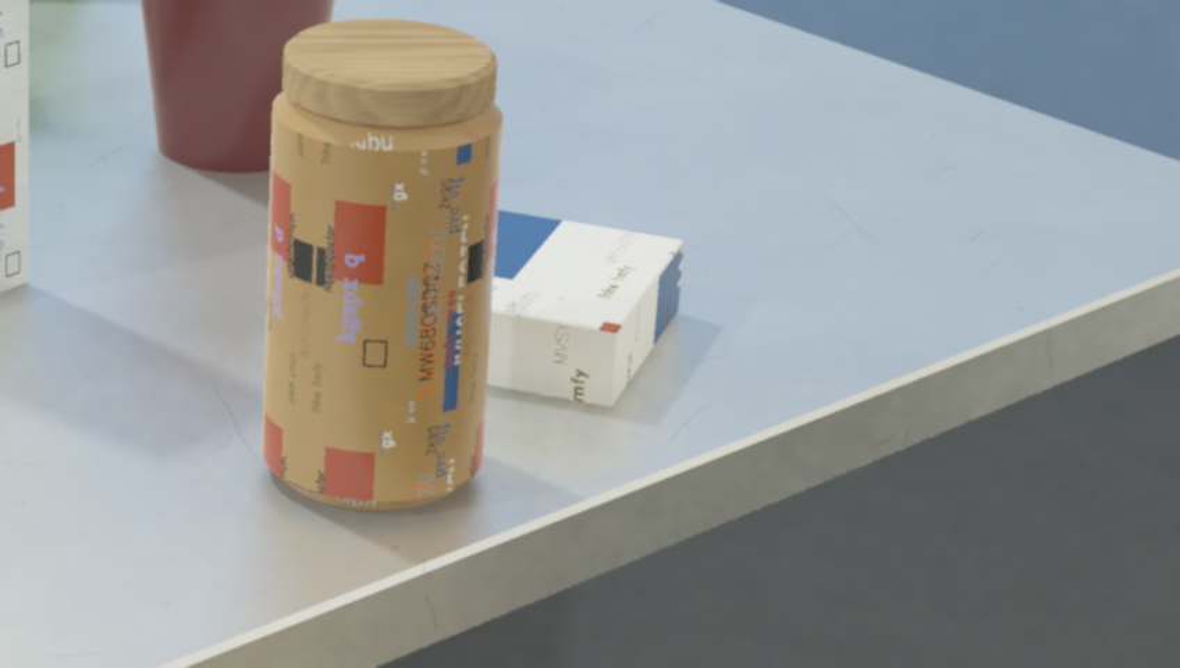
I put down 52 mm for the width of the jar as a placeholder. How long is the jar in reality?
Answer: 153 mm.
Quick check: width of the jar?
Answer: 70 mm.
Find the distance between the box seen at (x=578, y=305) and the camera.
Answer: 1107 mm.
